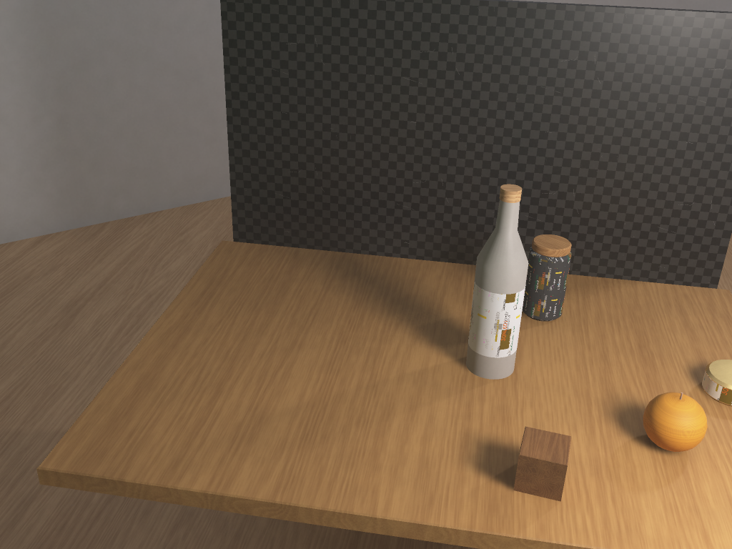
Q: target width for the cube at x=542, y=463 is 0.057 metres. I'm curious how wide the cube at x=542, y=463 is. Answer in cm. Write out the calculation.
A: Depth: about 95.2 cm
Edges: (518, 459), (566, 468)
Apparent size = sqrt((566 - 518)^2 + (468 - 459)^2) = 49 px
Focal length: about 780 px
Physical size = depth * apparent size / focal length = 95.2 * 49 / 780 = 6.0 cm
